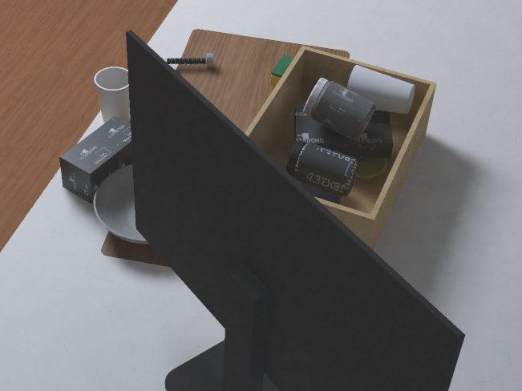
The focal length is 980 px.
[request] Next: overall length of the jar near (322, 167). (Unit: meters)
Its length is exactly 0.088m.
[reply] 0.088
